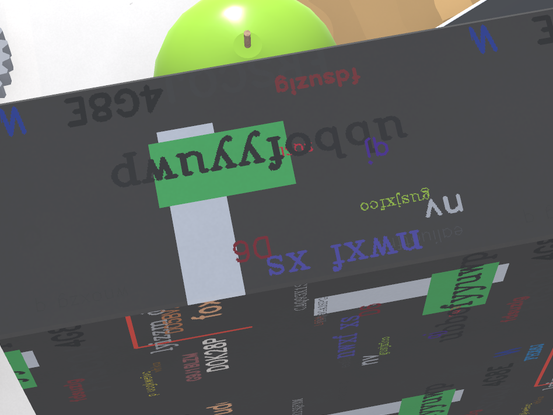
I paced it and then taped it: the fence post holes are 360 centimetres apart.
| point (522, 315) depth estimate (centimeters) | 46 |
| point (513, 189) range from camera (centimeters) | 41 |
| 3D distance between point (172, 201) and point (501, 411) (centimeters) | 19 |
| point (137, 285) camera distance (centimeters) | 40 |
